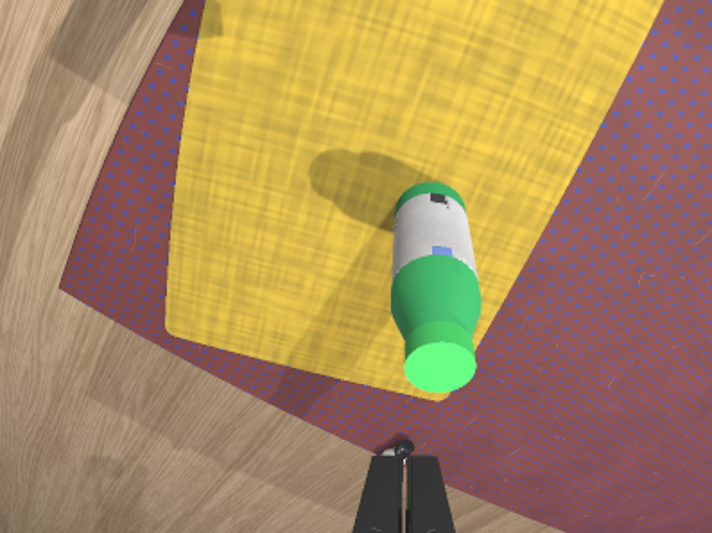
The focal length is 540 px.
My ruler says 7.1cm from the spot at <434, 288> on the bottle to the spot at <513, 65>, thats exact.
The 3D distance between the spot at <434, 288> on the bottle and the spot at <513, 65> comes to 7.1cm.
